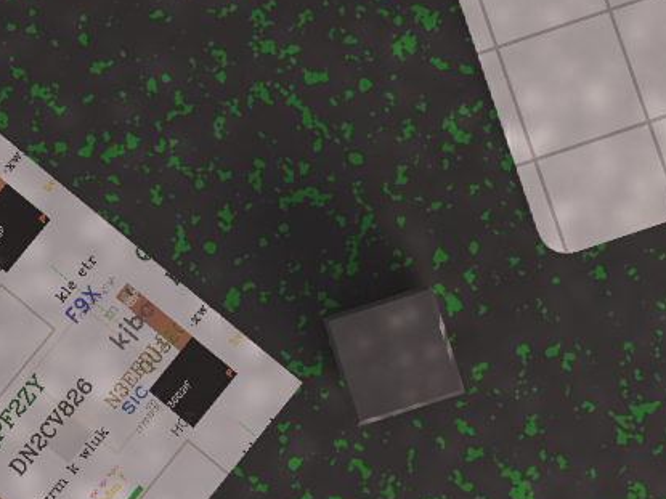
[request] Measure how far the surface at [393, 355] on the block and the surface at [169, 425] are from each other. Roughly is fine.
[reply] about 0.08 m
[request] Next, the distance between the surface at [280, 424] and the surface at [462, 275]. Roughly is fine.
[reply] about 0.07 m
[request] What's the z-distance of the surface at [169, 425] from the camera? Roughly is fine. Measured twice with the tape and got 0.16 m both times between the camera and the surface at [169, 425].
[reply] 0.16 m
